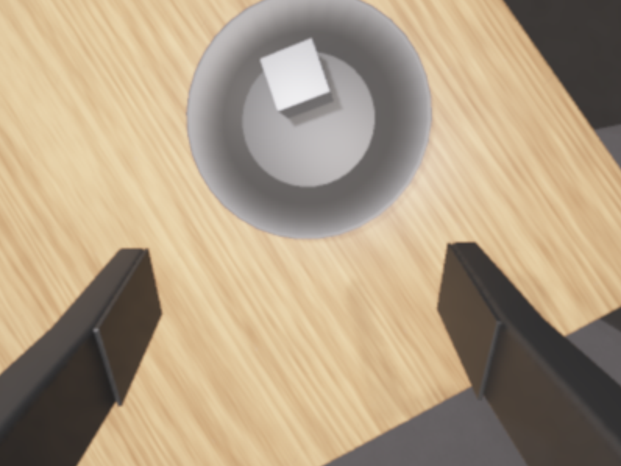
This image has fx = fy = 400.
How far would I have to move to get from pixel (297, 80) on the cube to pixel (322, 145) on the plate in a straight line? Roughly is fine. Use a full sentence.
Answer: The vector from pixel (297, 80) on the cube to pixel (322, 145) on the plate has a length of 6 cm.
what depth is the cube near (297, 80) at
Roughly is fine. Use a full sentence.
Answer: The camera depth at the cube near (297, 80) is 28 cm.
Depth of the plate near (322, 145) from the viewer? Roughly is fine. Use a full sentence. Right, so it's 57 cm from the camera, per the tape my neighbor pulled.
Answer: The plate near (322, 145) sits 57 cm from the camera.
